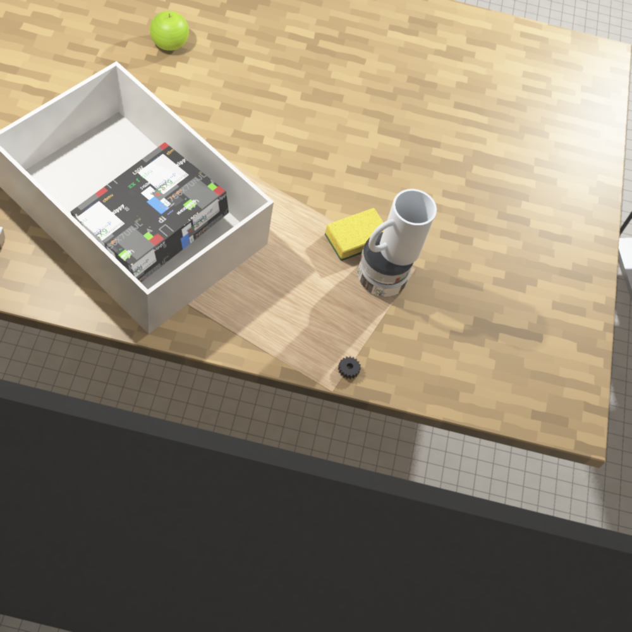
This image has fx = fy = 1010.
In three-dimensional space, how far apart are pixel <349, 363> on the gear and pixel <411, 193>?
0.28 meters
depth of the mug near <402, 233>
1.55 meters
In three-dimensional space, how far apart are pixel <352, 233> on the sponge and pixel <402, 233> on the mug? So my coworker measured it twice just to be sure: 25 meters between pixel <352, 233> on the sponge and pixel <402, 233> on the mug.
That 25 meters doesn't fit this picture. I'd estimate 0.16 meters.
